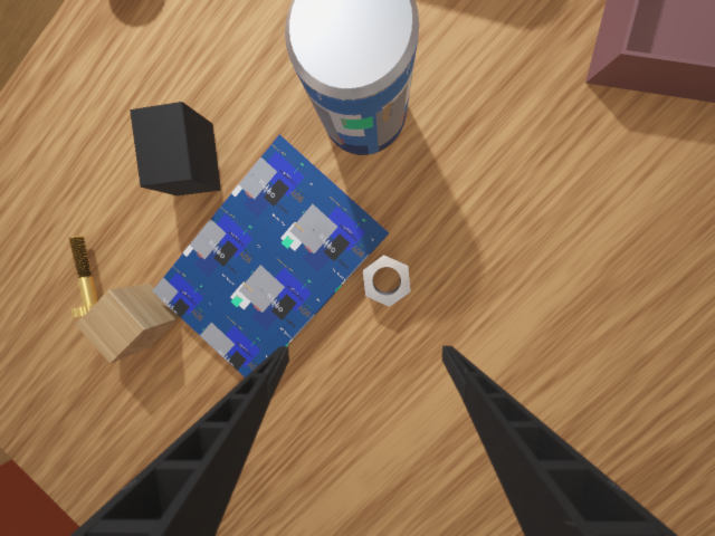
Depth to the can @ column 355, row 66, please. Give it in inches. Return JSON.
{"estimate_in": 6.4}
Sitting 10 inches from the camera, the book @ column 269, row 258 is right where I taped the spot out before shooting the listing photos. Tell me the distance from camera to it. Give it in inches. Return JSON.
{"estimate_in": 10}
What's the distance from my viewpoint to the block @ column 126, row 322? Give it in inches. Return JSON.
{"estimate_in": 9.6}
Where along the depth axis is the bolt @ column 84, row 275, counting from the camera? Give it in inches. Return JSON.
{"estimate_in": 10.8}
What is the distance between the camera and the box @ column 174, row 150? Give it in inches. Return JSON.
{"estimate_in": 9.1}
